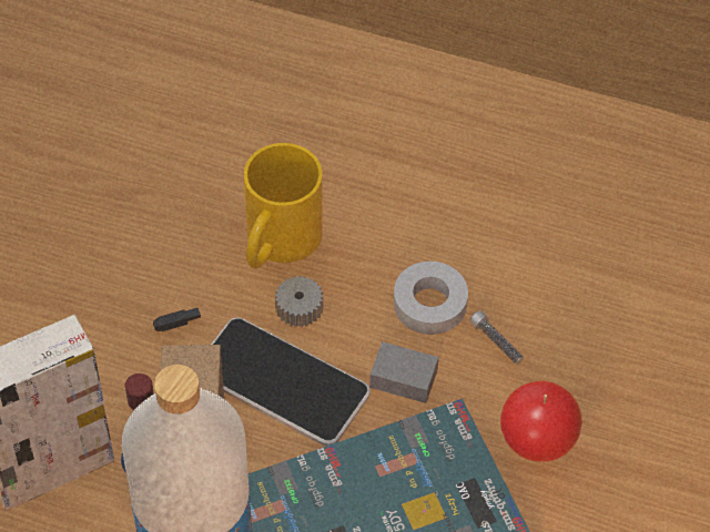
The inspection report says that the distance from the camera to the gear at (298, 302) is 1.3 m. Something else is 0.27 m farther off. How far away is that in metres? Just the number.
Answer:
1.57
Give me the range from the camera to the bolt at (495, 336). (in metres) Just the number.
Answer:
1.29
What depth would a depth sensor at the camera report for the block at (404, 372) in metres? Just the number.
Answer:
1.27
